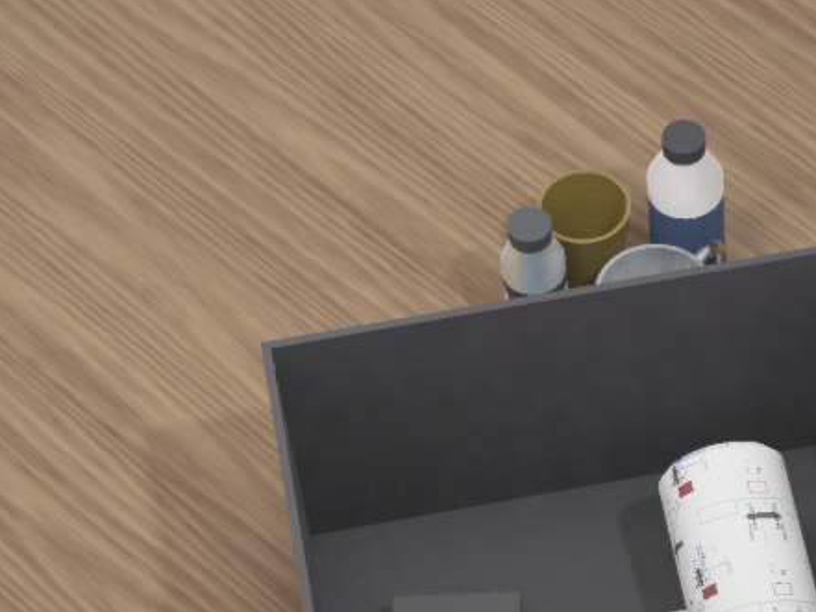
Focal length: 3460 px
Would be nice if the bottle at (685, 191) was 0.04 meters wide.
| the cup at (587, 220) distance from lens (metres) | 2.45 |
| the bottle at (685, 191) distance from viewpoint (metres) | 2.37 |
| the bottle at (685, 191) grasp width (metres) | 0.05 |
